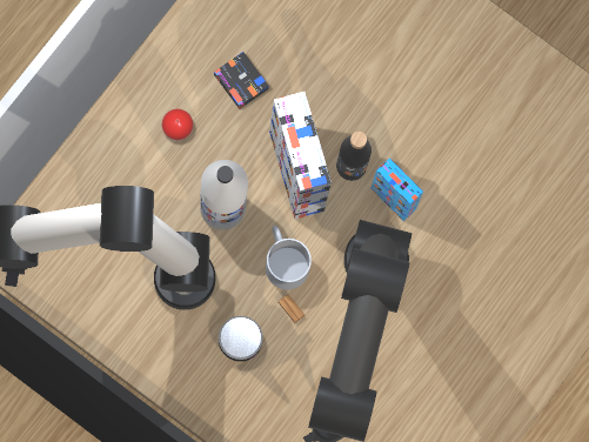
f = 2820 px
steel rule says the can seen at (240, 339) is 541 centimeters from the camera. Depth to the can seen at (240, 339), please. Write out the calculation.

Distance from the camera = 541.0 cm (your figure)
Answer: 541.0 cm
